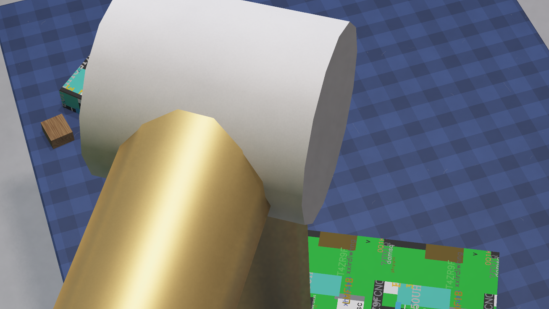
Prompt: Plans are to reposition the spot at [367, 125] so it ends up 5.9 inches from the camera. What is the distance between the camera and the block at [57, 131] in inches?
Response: Around 50.9 inches

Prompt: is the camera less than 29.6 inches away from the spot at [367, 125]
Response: No

